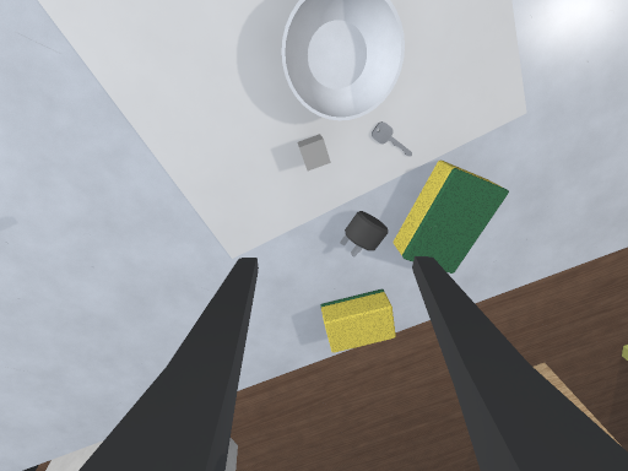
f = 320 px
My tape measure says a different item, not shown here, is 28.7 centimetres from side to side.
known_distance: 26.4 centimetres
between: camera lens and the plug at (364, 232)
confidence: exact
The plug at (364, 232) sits 26.4 centimetres from the camera.
